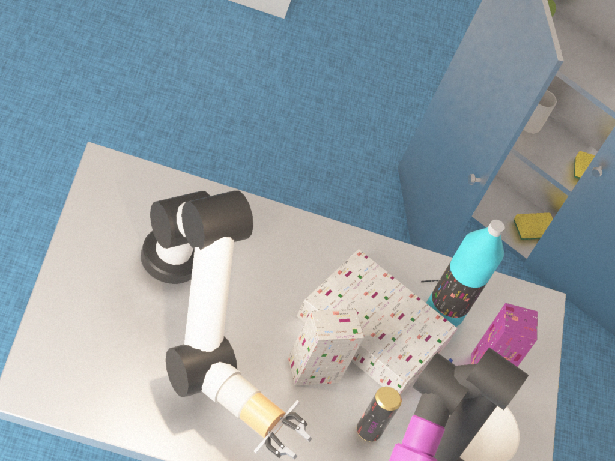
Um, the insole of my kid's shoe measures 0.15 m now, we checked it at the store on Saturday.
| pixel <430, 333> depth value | 3.08 m |
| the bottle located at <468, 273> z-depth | 3.03 m |
